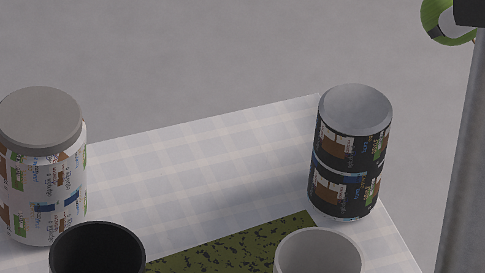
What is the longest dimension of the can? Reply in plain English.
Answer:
It comes to about 0.4 feet.
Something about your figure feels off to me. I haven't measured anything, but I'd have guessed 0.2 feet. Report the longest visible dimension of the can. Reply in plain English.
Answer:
I'd put the can at 0.4 feet.
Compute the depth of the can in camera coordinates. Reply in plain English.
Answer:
Somewhere near 4.6 feet.
